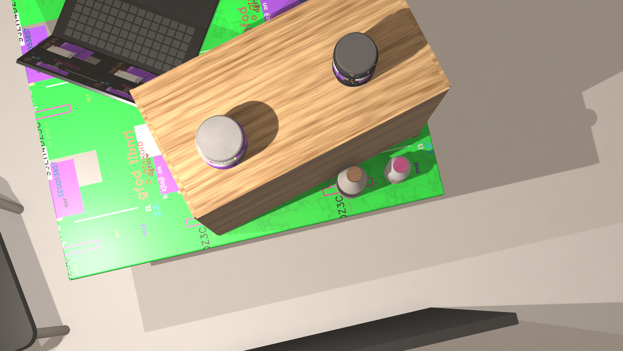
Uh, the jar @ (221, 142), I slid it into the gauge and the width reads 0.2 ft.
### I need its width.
0.2 ft

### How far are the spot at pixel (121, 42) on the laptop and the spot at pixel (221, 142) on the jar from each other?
1.9 ft

